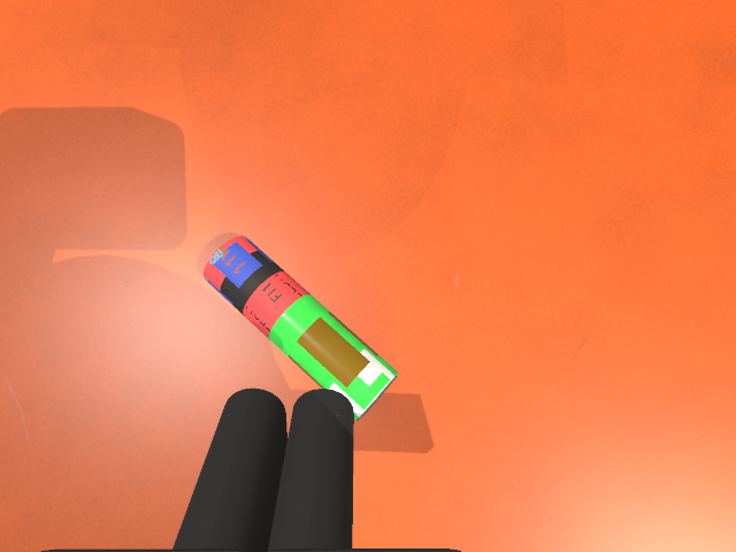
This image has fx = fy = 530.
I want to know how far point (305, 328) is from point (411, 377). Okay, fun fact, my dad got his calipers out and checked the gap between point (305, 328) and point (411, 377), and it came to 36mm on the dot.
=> 36mm.
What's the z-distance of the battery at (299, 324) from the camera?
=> 143mm.
